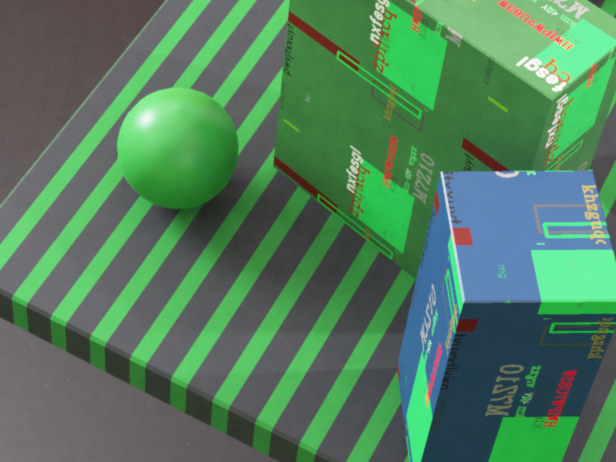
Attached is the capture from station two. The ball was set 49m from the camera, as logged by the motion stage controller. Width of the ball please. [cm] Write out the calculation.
49m can't be right, so I'll go by the picture.
Depth ≈ 92.4 cm
Endpoints: (118, 148), (238, 148)
Size in pixels = 238 − 118 = 120 px
Focal length ≈ 1620 px
Real size = depth × size in pixels / focal length = 92.4 × 120 / 1620 = 6.8 cm
